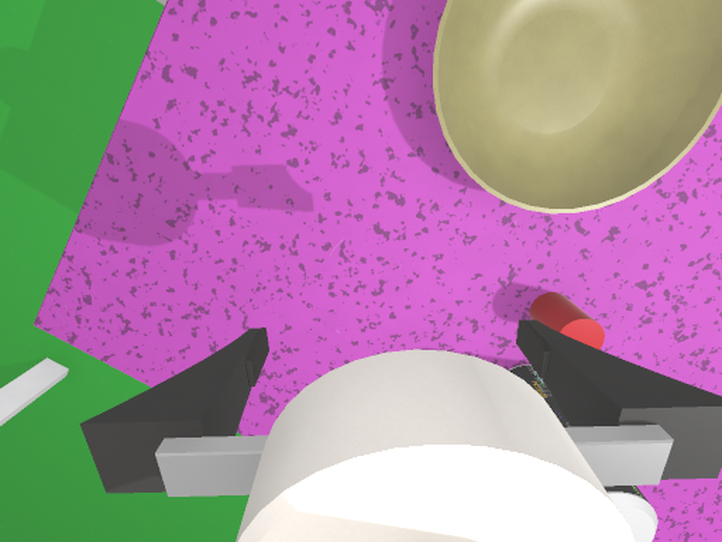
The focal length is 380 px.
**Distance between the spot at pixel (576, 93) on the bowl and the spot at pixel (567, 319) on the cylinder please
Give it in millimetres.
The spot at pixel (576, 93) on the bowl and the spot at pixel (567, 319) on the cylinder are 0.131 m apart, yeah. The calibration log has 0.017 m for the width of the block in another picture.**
131

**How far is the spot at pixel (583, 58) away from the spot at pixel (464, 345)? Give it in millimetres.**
190

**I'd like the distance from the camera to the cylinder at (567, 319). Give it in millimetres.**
226

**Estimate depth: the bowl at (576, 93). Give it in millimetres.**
218

